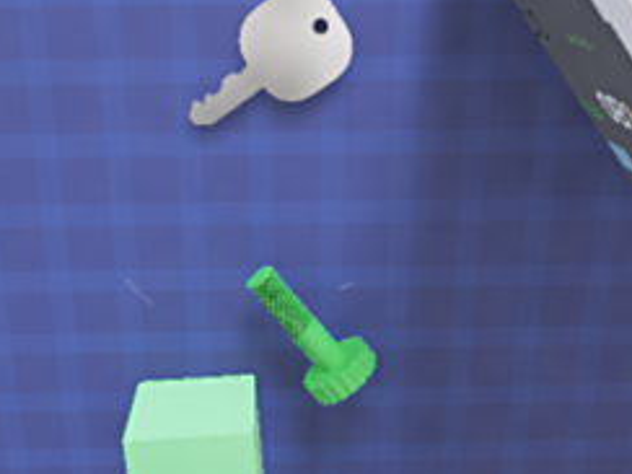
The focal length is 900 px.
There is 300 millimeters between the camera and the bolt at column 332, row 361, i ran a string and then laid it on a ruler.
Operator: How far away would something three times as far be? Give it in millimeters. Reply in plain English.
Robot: It works out to 900 millimeters.
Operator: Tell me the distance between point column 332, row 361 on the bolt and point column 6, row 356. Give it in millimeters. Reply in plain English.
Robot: 116 millimeters
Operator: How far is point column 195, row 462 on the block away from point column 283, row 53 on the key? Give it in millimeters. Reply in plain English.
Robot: I get 132 millimeters.
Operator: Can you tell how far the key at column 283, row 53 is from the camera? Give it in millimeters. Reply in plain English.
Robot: Depth: 283 millimeters.
